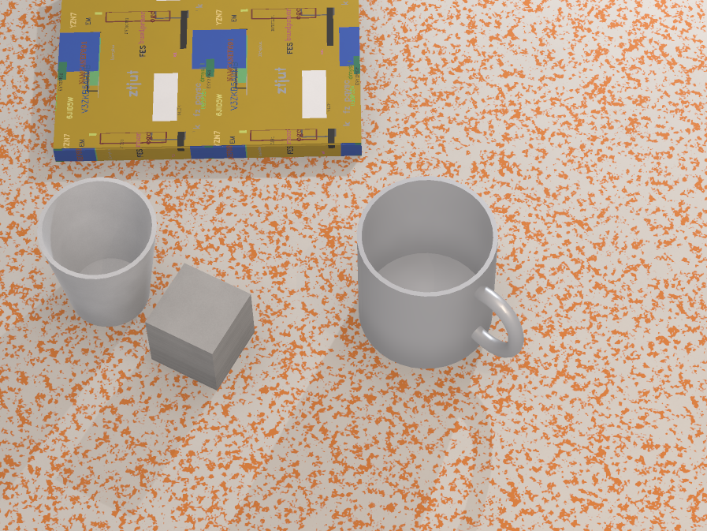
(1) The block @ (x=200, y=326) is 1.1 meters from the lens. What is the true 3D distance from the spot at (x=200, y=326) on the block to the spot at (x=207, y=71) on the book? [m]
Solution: 0.16
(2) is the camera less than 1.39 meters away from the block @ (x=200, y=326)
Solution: yes
